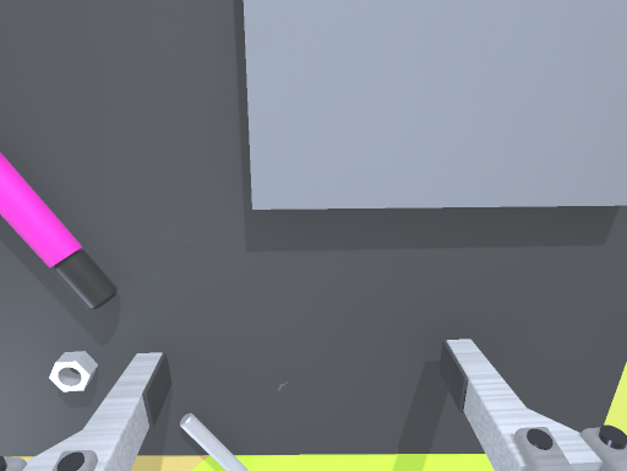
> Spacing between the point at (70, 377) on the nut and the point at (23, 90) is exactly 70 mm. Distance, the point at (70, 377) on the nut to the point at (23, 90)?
70 mm
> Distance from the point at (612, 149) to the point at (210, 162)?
92 mm
